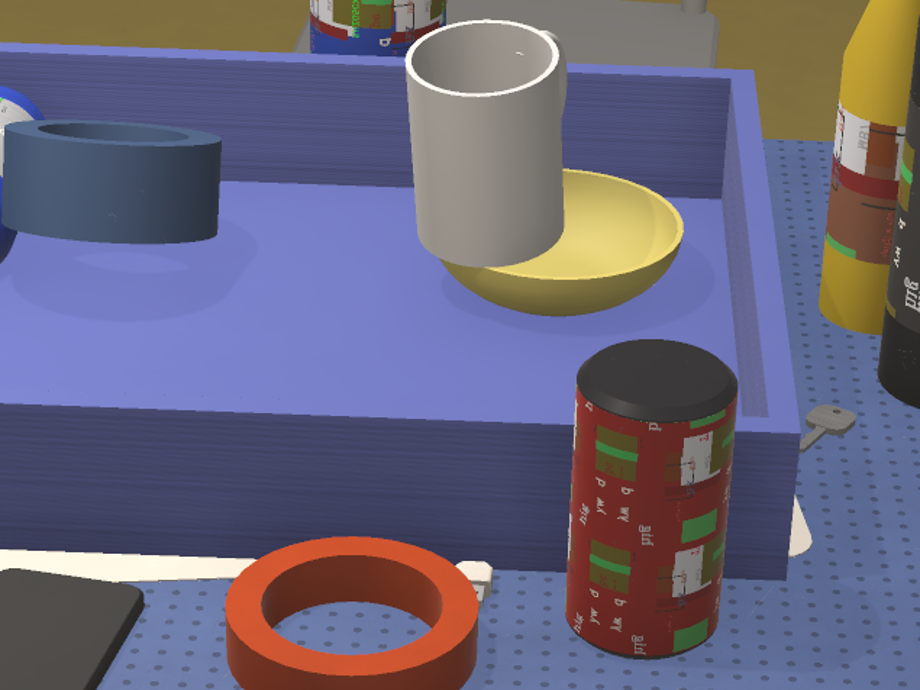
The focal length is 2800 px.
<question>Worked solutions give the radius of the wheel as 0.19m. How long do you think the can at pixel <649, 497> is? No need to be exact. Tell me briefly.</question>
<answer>The true length of the can at pixel <649, 497>, not its pixel size, is 0.13m.</answer>
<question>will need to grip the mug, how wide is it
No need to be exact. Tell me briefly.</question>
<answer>The physical width of the mug comes out to 0.07m.</answer>
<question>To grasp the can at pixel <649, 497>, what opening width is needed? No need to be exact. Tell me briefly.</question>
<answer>The width of the can at pixel <649, 497> is 0.06m.</answer>
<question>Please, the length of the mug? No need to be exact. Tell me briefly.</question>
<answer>The longest visible dimension of the mug is 0.12m.</answer>
